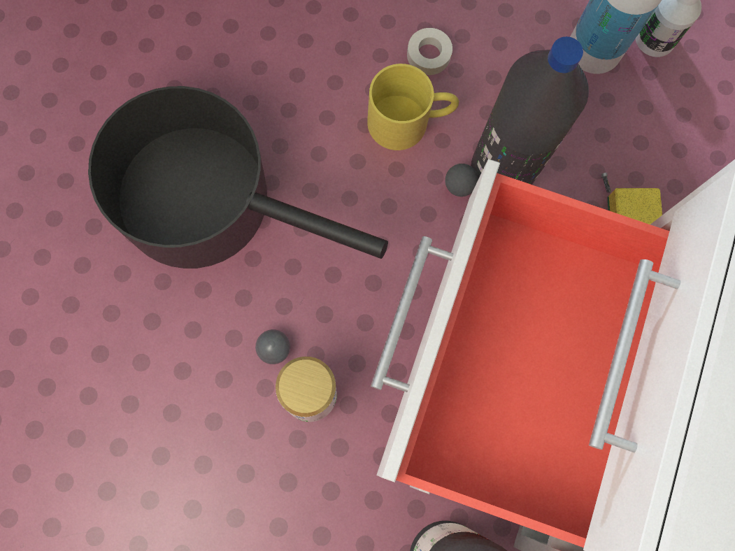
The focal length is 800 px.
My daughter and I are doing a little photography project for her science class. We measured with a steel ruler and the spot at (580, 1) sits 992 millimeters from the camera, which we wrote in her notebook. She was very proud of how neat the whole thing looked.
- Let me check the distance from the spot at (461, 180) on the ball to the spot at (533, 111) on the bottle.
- Straight line: 184 millimeters.
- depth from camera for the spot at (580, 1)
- No need to estimate: it's 992 millimeters.
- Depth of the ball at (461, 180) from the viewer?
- The depth is 896 millimeters.
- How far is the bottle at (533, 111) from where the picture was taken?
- The camera is 722 millimeters from the bottle at (533, 111).
